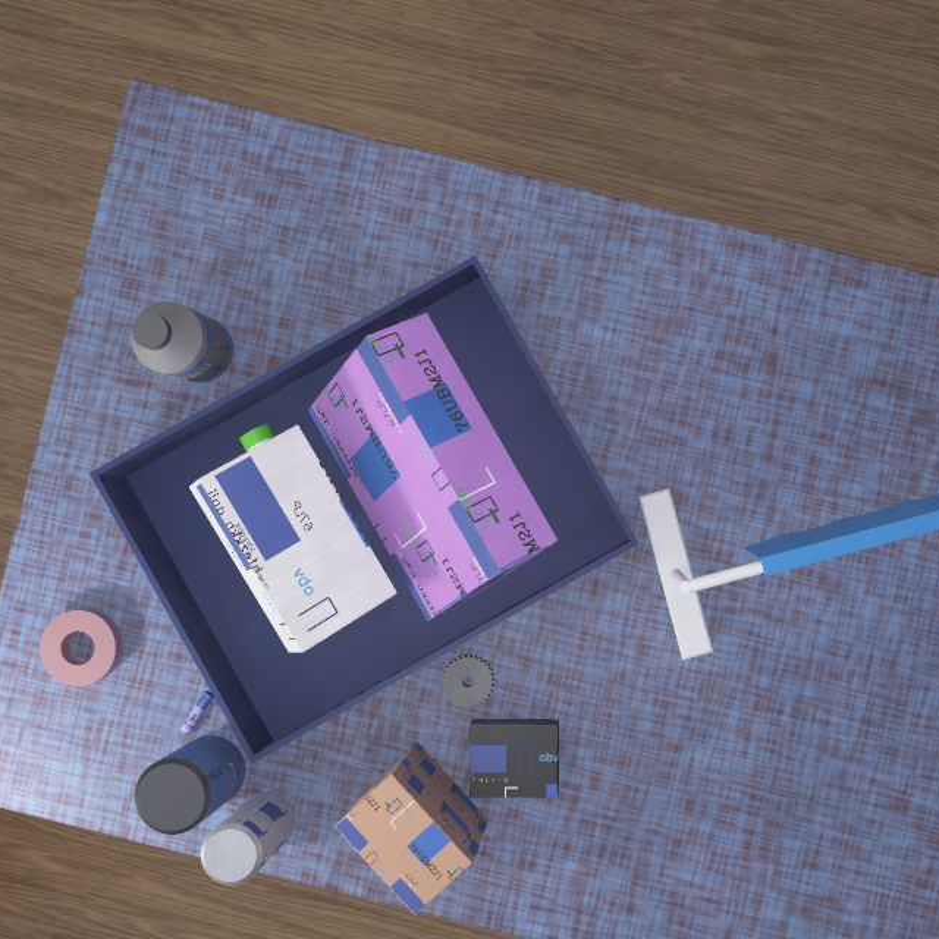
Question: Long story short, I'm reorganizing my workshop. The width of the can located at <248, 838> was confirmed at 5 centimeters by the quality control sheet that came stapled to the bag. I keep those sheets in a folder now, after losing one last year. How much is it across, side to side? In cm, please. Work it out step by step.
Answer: Real span = 5.0 cm (as stated)
No estimate is needed, so the answer is 5.0 cm.
